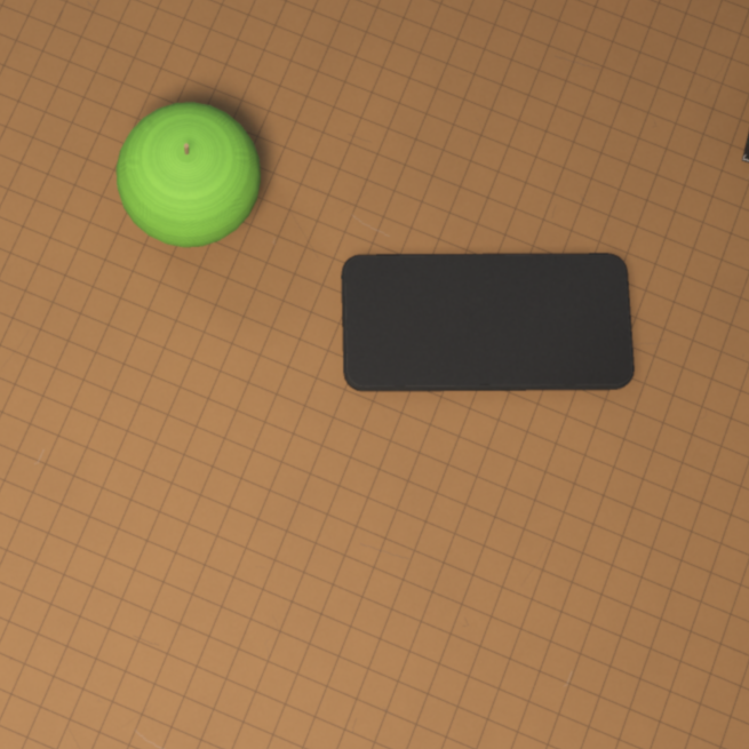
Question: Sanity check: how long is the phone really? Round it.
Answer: 16 cm

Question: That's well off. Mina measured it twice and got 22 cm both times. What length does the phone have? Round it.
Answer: 22 cm

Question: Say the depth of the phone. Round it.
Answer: 122 cm

